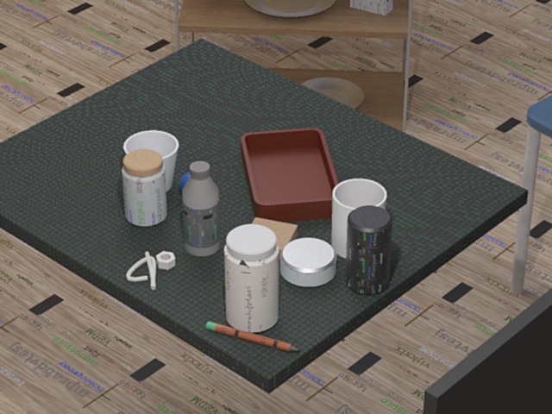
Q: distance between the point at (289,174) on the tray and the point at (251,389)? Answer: About 0.74 metres.
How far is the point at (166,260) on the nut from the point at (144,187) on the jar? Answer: About 0.13 metres.
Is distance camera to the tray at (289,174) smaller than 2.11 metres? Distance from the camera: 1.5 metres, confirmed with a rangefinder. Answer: Yep.
